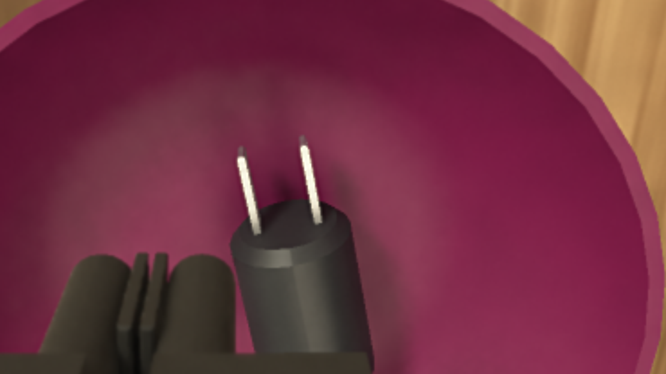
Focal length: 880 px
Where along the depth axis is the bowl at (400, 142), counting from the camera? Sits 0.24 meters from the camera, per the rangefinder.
0.24 meters

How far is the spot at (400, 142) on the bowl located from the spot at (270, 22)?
0.053 meters

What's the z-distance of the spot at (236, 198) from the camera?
0.243 meters

